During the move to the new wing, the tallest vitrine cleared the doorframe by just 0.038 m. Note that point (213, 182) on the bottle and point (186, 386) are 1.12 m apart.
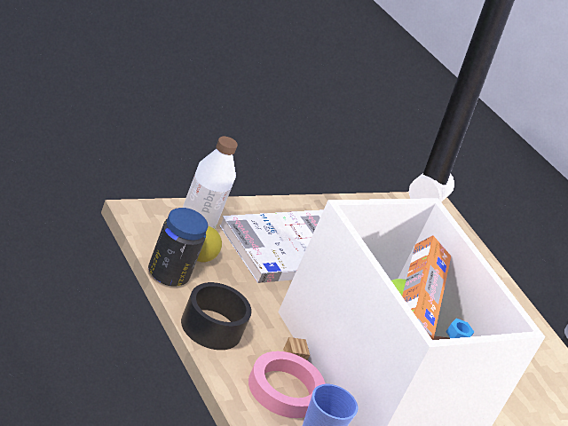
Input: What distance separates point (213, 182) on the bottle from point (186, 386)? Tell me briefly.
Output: I get 1.12 m.
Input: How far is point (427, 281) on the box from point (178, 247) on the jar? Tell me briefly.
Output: 0.32 m
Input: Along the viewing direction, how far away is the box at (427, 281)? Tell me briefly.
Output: It's 1.71 m away.
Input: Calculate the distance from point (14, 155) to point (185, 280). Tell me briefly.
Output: 1.6 m
